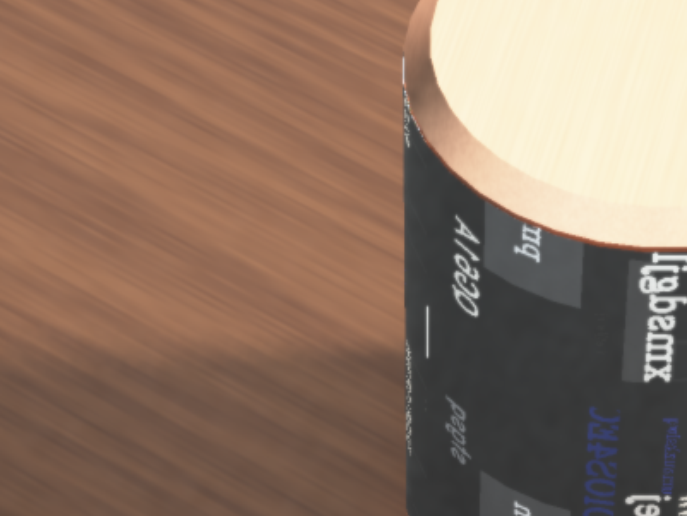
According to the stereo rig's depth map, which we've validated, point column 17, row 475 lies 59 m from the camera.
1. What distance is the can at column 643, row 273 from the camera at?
Approximately 48.5 cm.
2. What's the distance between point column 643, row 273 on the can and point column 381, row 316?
Approximately 13.5 cm.
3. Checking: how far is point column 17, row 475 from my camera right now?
That 59 m doesn't fit this picture. I'd estimate 59.2 cm.
